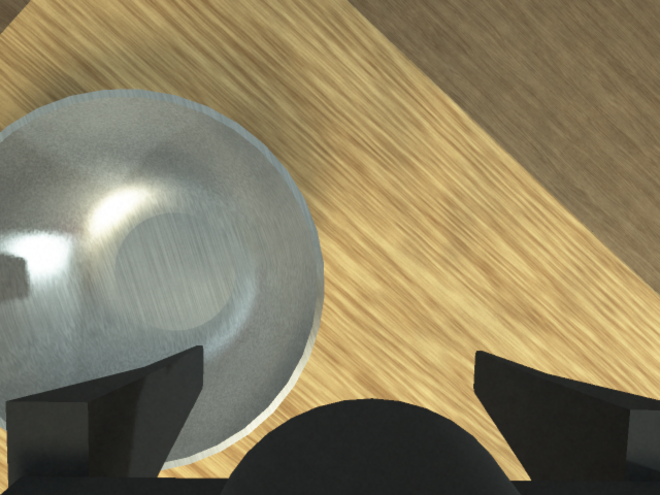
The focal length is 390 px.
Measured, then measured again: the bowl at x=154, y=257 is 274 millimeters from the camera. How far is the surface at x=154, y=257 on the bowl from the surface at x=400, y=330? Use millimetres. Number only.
187

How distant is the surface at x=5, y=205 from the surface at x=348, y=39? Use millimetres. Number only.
244

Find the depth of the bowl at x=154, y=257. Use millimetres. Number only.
274

